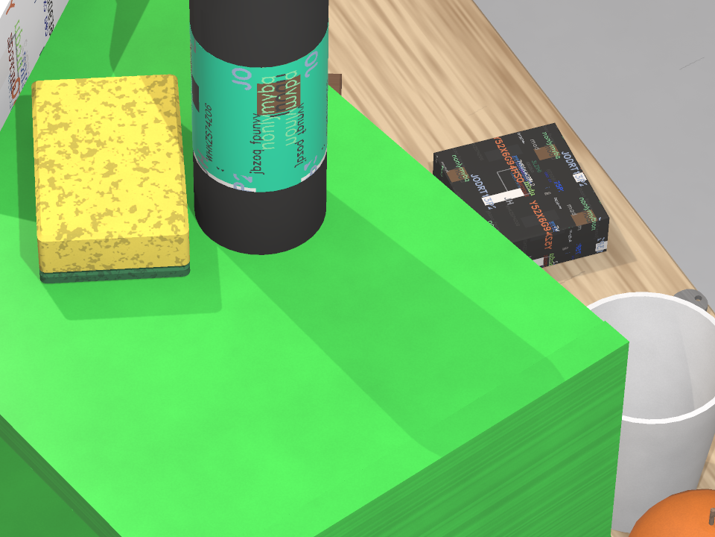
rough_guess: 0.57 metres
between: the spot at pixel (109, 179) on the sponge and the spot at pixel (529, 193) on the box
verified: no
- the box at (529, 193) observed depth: 2.05 metres.
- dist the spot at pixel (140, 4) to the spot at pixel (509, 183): 0.31 metres.
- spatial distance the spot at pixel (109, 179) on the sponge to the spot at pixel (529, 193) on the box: 0.41 metres.
